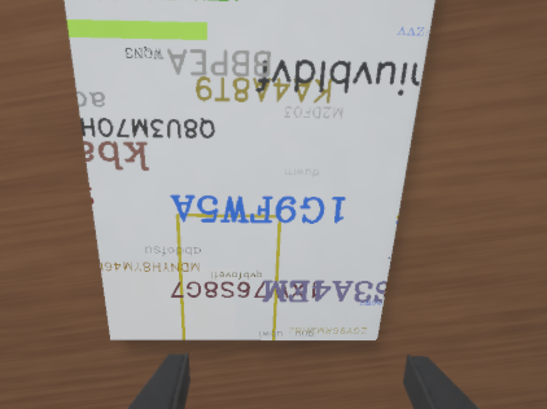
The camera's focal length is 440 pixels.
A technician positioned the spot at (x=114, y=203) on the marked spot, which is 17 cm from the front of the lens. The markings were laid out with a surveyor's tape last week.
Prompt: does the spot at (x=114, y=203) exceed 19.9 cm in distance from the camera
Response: No

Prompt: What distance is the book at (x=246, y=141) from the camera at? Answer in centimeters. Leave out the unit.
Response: 16.4

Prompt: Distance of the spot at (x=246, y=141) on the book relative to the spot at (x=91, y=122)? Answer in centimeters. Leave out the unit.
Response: 5.7

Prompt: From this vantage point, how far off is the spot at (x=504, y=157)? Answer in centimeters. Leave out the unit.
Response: 18.2

